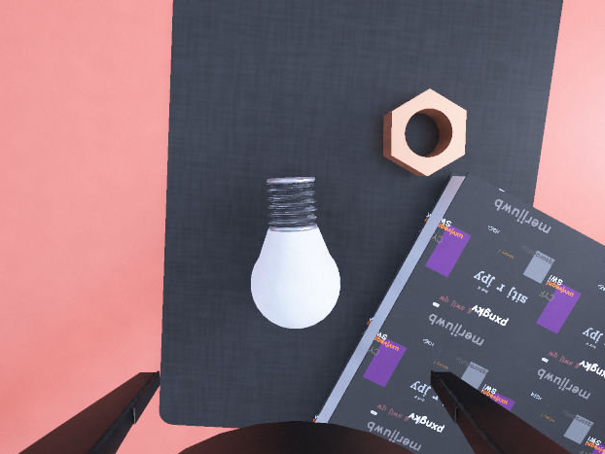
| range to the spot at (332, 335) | 262 millimeters |
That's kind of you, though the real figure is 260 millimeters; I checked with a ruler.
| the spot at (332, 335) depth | 260 millimeters |
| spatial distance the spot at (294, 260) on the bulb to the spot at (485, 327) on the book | 112 millimeters |
